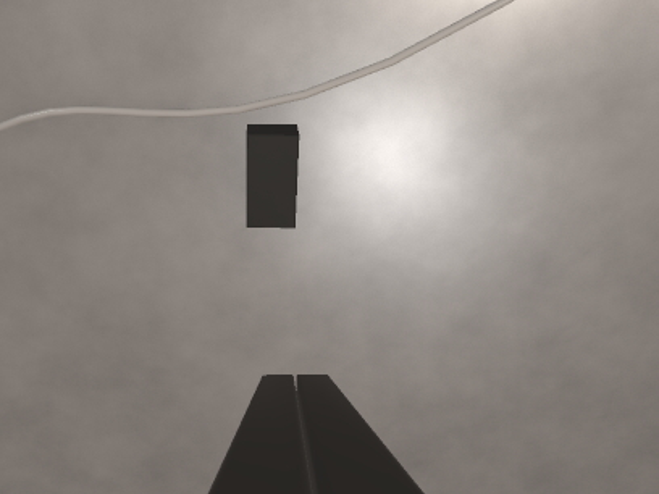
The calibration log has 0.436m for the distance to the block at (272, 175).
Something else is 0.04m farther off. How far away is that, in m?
0.476m

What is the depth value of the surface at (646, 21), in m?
About 0.441m

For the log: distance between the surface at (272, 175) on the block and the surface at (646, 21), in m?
About 0.267m

